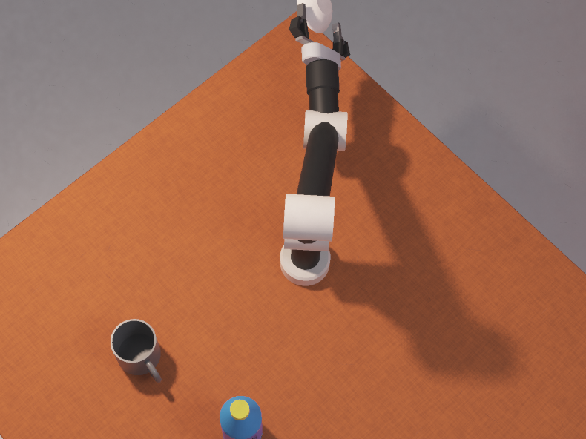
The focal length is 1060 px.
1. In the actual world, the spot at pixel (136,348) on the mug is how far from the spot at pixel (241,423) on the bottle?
I get 0.28 m.
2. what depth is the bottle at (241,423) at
The depth is 1.64 m.
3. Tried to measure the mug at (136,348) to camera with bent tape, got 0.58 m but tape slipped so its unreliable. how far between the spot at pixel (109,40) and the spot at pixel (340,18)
0.7 m
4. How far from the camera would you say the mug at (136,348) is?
It's roughly 1.83 m from the lens.
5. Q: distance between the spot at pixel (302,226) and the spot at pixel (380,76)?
That's roughly 1.63 m.
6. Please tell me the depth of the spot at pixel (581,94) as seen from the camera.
The spot at pixel (581,94) sits about 3.11 m away.
